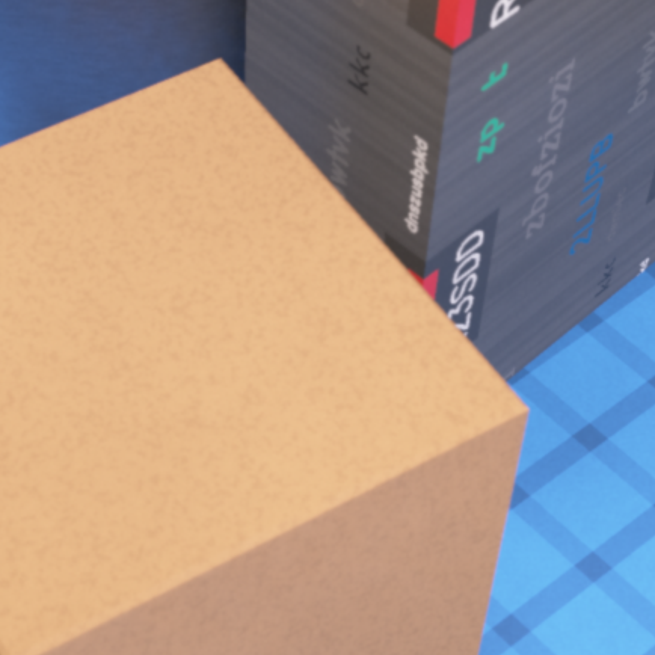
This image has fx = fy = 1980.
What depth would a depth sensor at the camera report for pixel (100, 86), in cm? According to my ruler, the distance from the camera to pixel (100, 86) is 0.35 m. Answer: It's 35 centimetres.
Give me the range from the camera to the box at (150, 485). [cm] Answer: The camera is 23.3 centimetres from the box at (150, 485).
